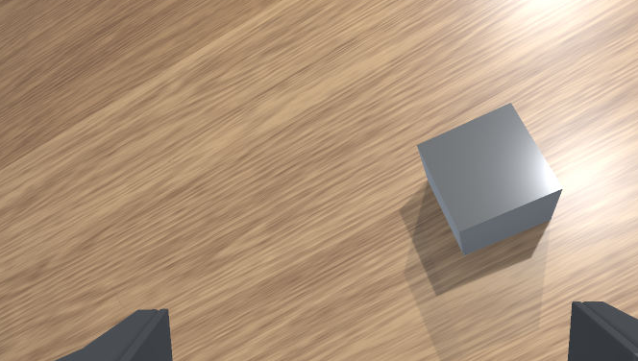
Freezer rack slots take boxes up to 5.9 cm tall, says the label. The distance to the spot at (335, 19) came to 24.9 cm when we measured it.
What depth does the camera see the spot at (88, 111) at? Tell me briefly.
It's 125.2 cm away.
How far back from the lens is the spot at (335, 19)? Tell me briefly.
The stated value is 24.9 cm.
